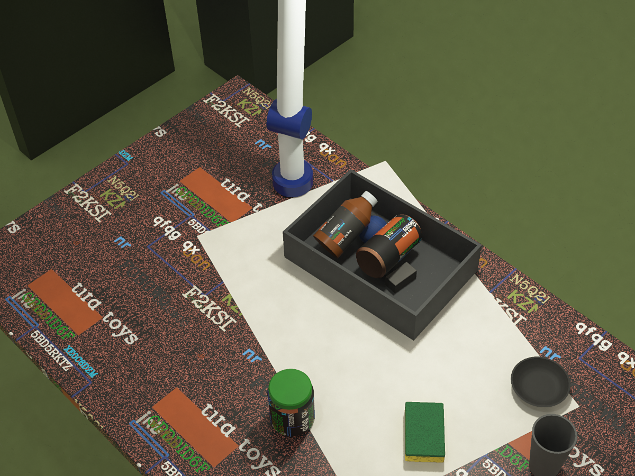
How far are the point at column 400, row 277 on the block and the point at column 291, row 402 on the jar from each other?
It's about 0.36 meters.
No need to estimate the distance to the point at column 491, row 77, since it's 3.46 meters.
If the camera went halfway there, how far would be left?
That would be 1.73 meters.
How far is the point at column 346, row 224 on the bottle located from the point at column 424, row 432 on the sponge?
0.41 meters
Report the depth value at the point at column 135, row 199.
The camera is 2.02 meters from the point at column 135, row 199.
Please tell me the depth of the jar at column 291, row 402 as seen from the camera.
1.6 meters from the camera.
